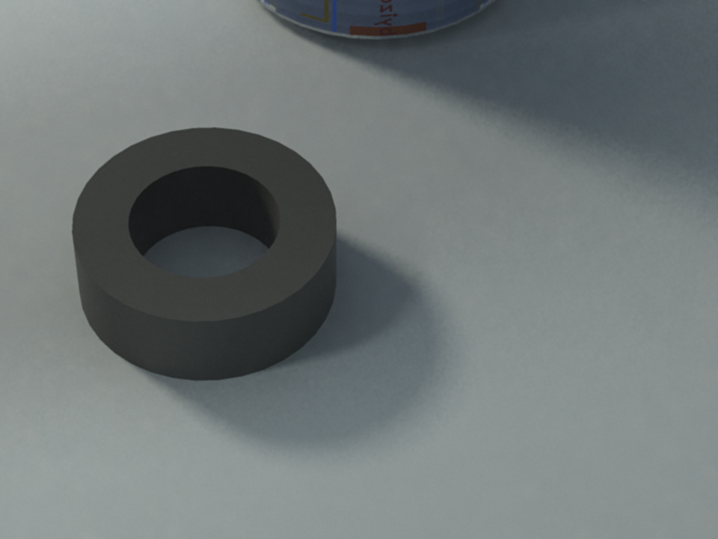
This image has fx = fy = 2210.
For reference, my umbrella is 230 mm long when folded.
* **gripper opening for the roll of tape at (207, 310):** 54 mm
